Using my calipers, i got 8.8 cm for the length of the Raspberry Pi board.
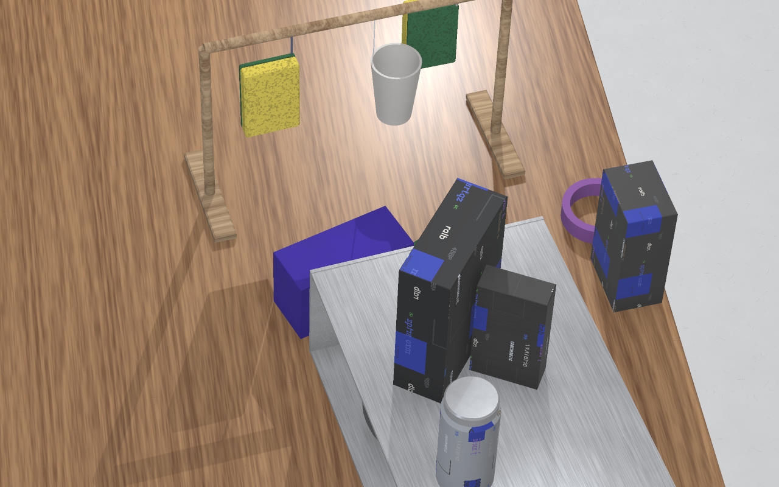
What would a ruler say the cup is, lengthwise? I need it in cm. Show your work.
Depth ~ 312.1 cm
Edges: (394, 42), (403, 123)
Size in the image = sqrt((403 - 394)**2 + (123 - 42)**2) = 81 px
Focal length ~ 2400 px
Real size = depth * size in the image / focal length = 312.1 * 81 / 2400 = 10.5 cm
